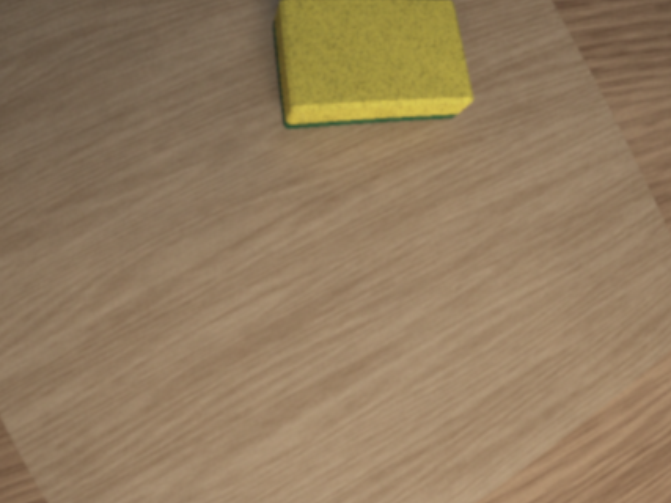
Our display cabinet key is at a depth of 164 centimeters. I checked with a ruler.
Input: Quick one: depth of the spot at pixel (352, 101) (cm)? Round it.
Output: Approximately 26 centimeters
